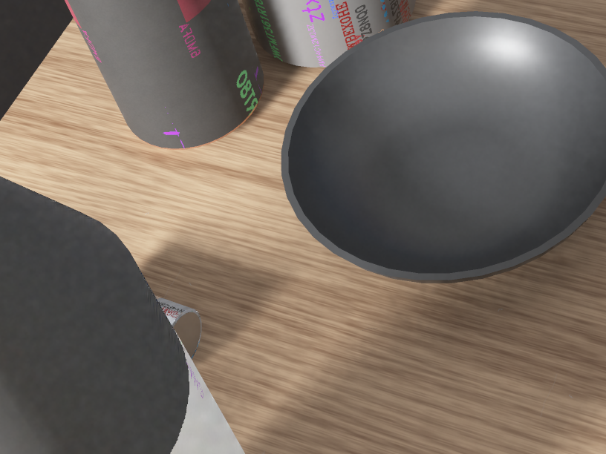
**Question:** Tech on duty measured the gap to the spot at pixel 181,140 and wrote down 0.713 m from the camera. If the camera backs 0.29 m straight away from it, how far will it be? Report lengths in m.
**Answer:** 1.003 m

